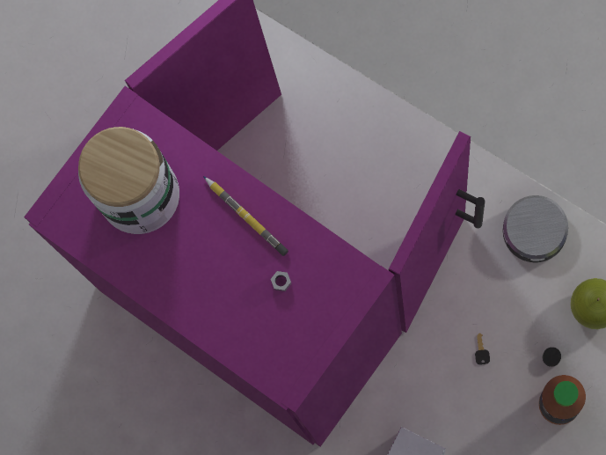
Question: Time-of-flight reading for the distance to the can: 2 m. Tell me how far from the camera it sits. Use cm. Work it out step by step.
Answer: Distance ≈ 200.0 cm (given)
No estimate is needed, so the answer is 200.0 cm.
